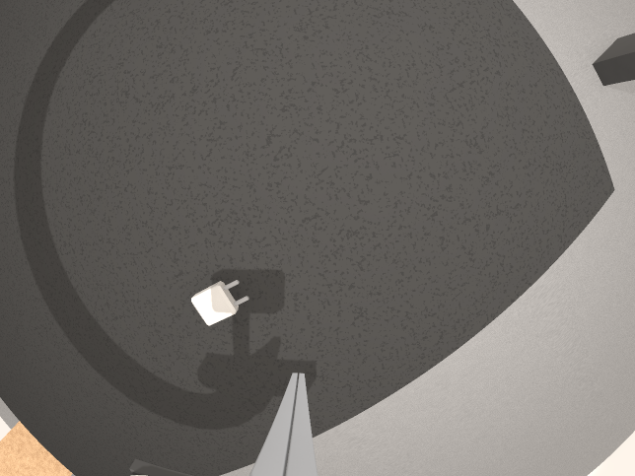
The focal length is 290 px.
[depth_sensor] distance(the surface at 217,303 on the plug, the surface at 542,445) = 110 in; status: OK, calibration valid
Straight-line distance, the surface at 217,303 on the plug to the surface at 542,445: 110 in.
